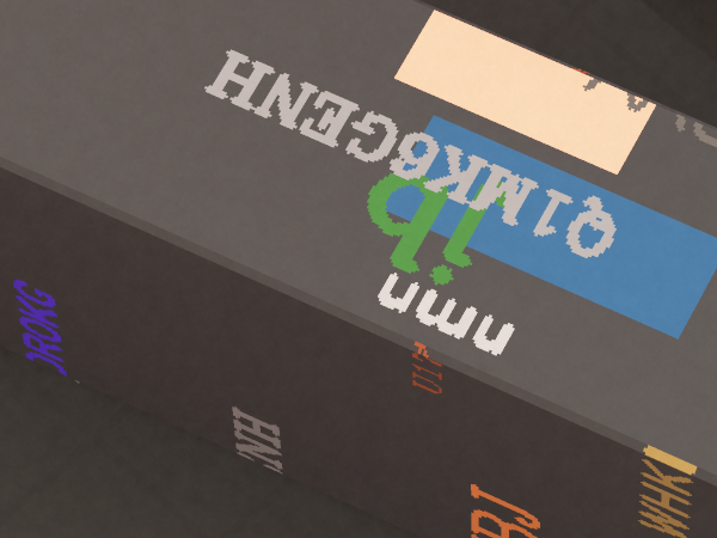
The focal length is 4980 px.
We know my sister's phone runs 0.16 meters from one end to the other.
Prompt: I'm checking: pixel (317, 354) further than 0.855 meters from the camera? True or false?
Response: False.

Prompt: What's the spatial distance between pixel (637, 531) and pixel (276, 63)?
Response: Around 0.065 meters.

